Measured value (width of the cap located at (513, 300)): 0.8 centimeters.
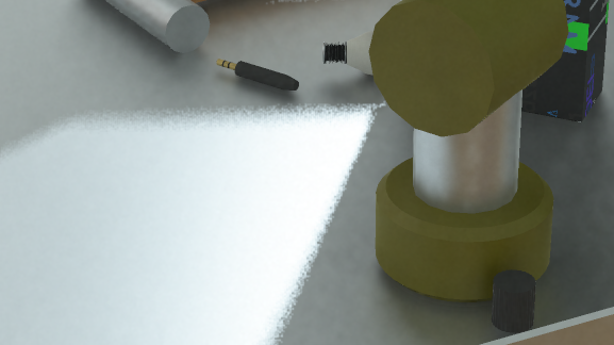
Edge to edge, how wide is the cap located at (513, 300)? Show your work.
Physical size ~ 0.8 cm (from the question)
So the width is 0.8 cm.
